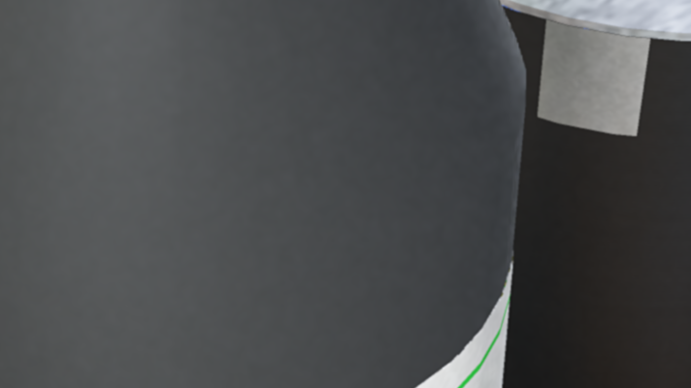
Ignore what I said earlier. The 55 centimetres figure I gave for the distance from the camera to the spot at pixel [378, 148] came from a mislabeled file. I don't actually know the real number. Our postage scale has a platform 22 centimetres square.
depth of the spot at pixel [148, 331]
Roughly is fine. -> 12 centimetres
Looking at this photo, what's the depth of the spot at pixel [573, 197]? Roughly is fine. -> 19 centimetres
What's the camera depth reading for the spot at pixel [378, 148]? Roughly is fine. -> 12 centimetres
